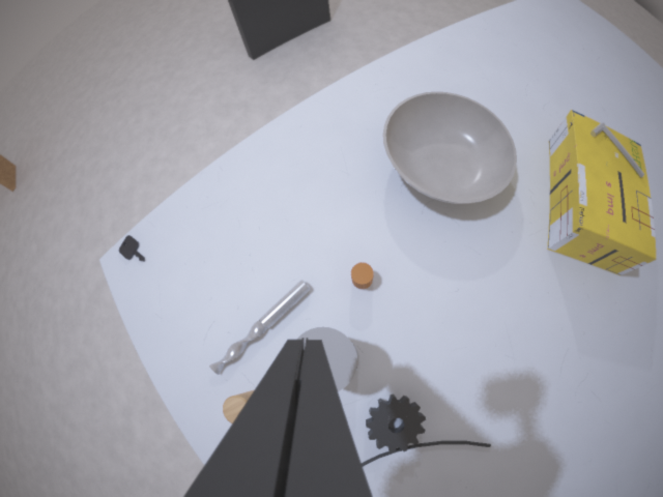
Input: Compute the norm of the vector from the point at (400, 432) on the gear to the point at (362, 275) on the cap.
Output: roughly 0.133 m
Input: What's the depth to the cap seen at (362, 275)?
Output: The camera is 0.265 m from the cap seen at (362, 275).
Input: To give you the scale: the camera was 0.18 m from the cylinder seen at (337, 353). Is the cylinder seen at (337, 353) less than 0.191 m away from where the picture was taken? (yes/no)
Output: Yes.
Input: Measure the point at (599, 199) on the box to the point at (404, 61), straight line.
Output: Straight line: 0.27 m.
